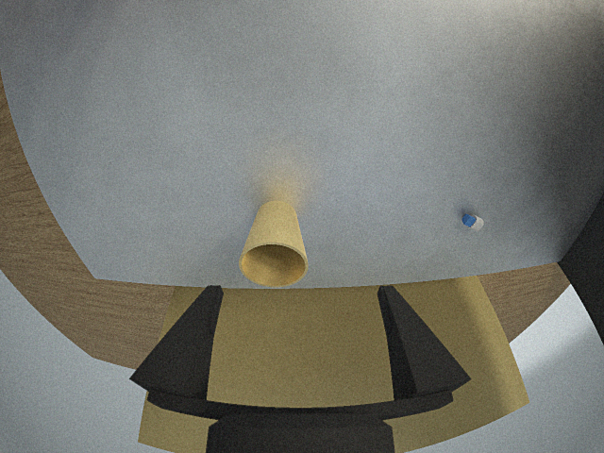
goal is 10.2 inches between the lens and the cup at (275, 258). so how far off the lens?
Around 12 inches.

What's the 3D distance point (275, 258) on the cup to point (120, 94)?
Around 10.4 inches.

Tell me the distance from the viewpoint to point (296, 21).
Around 7 inches.

